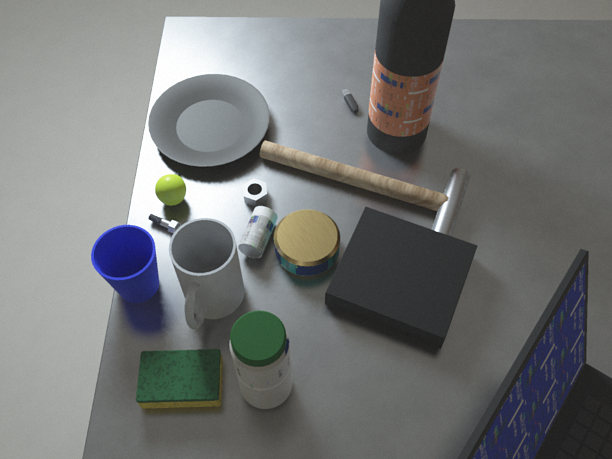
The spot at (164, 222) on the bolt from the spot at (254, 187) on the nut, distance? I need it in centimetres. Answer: 13.1 cm
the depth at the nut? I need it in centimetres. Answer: 93.6 cm
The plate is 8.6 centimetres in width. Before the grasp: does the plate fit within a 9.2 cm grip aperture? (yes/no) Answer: yes
